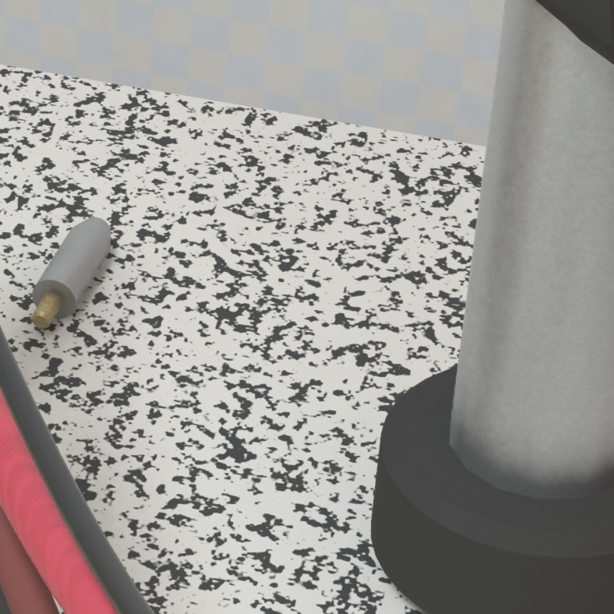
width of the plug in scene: 1.2 cm
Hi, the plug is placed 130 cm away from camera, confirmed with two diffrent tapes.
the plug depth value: 130 cm
